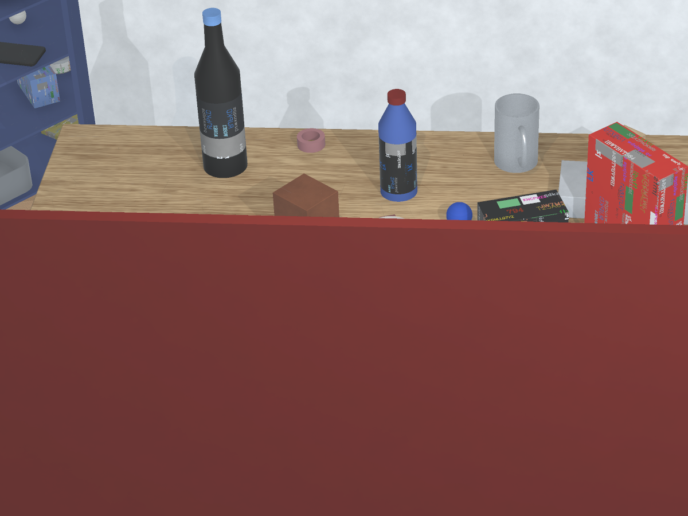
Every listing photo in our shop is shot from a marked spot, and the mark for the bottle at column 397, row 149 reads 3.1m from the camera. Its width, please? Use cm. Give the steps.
Distance = 310.0 cm (from the question)
Edges: (379, 145), (416, 145)
Span in the image = 416 - 379 = 37 px
Focal length ≈ 1880 px
Physical span = distance * span in the image / focal length = 310.0 * 37 / 1880 = 6.1 cm
